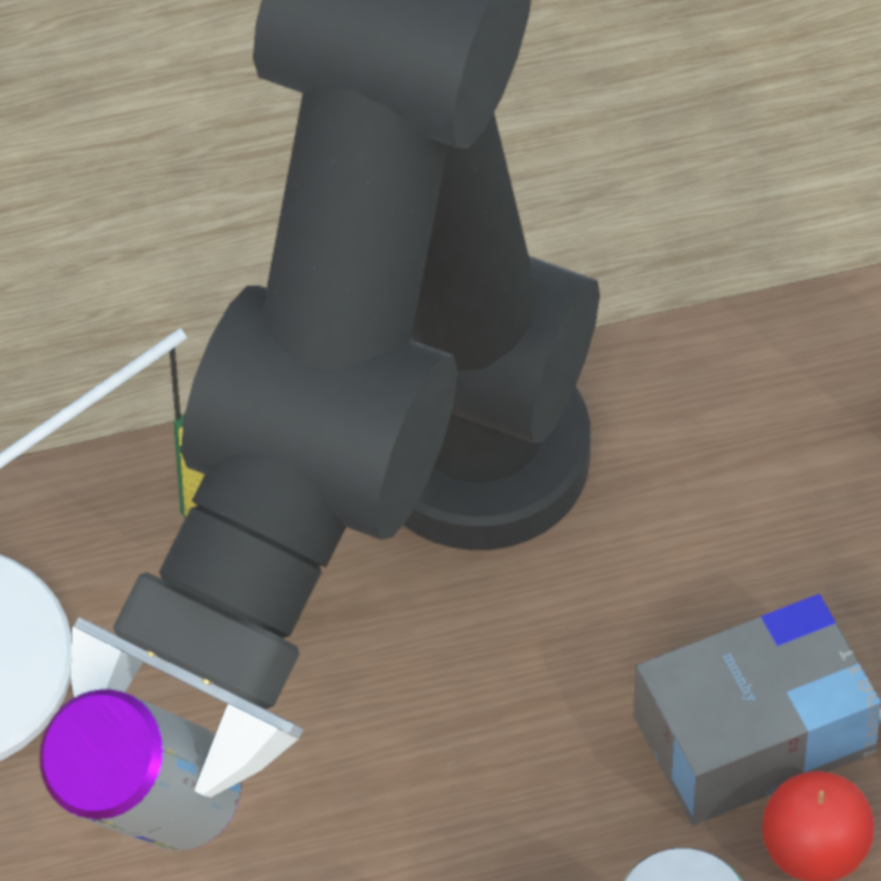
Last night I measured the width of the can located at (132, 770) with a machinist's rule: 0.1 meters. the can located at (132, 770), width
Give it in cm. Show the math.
Actual size ~ 10.0 cm, as given
Answer: 10.0 cm
